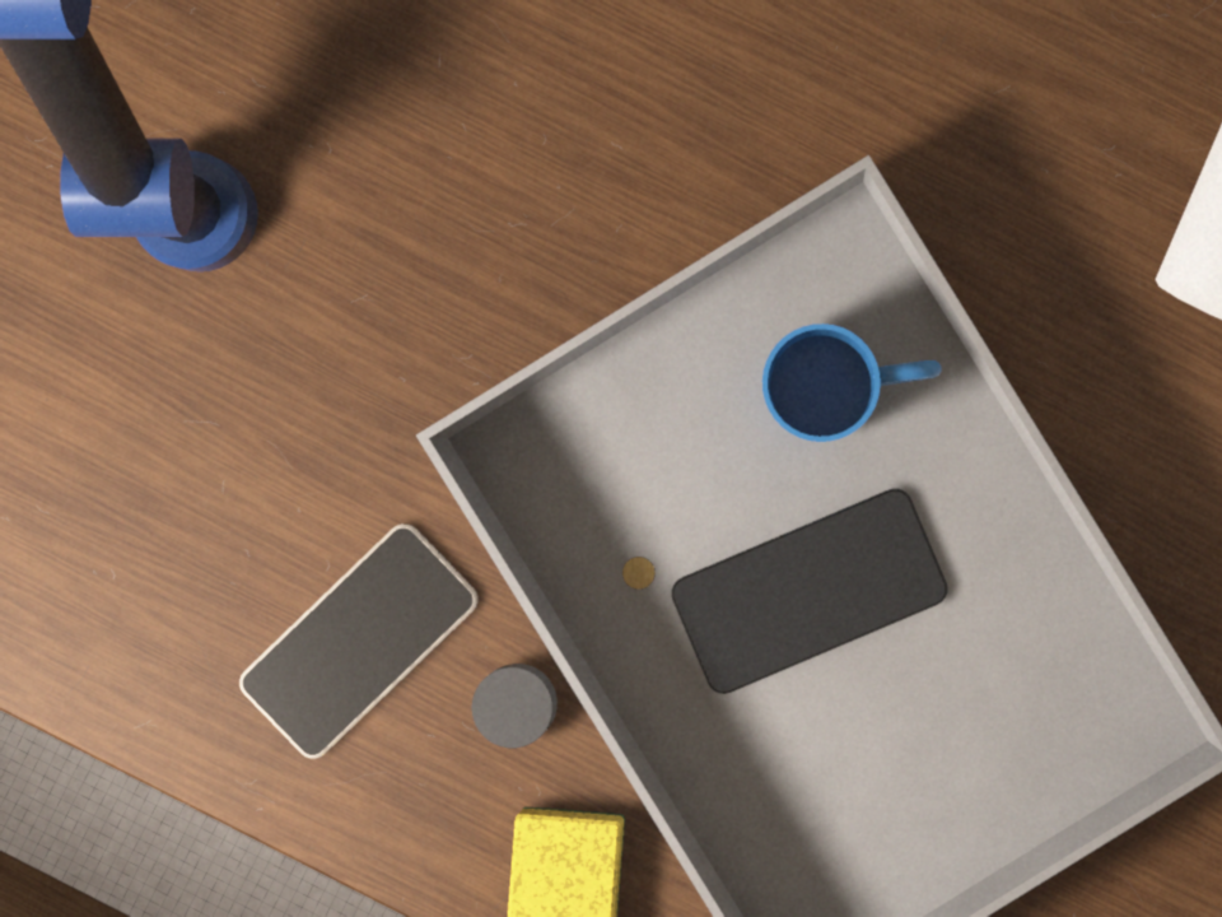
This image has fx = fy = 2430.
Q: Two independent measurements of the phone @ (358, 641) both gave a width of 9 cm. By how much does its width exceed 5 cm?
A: 4 cm
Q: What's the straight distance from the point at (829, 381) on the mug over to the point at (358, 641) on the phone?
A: ~43 cm
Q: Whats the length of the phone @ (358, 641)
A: ~19 cm
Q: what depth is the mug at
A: ~193 cm
